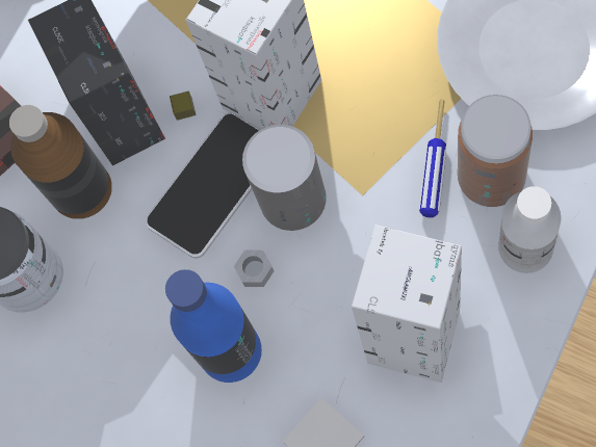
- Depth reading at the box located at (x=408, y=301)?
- Approx. 102.3cm
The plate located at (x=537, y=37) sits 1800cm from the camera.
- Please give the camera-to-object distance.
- That 1800cm doesn't fit this picture. I'd estimate 131.3cm.
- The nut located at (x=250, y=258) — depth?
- Approx. 126.6cm
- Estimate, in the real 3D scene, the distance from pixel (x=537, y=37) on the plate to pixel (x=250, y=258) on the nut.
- Approx. 37cm
